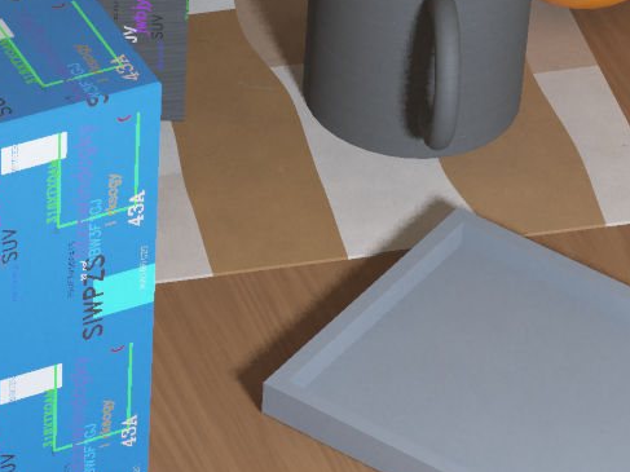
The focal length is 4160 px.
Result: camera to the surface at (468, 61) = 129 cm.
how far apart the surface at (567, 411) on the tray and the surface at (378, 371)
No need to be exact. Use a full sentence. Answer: A string stretched from the surface at (567, 411) on the tray to the surface at (378, 371) would measure 6 cm.
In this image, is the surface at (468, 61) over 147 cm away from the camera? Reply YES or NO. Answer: NO
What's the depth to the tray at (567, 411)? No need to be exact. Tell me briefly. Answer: The depth of the tray at (567, 411) is 122 cm.
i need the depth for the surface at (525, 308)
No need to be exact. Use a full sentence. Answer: The camera sees the surface at (525, 308) at a depth of 125 cm.
